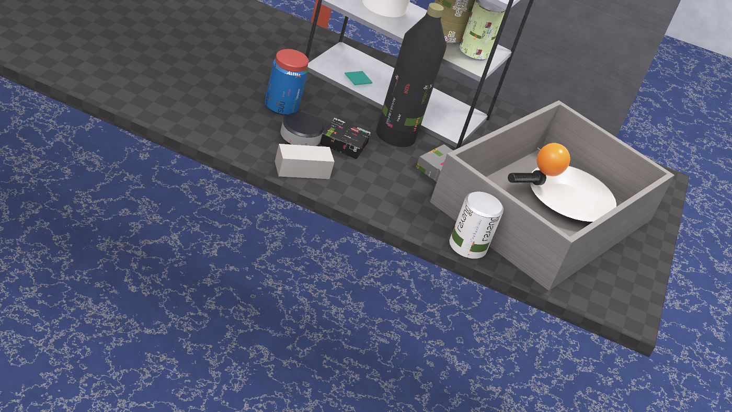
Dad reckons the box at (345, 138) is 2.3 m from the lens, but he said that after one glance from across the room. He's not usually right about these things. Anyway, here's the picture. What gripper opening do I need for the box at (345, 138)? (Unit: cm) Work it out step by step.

Depth ≈ 215.3 cm
Opposite edges: (325, 130), (365, 146)
Size in the image = √((365 - 325)² + (146 - 130)²) = 43 px
Focal length ≈ 1060 px
Physical size = depth · size in the image / focal length = 215.3 · 43 / 1060 = 8.7 cm
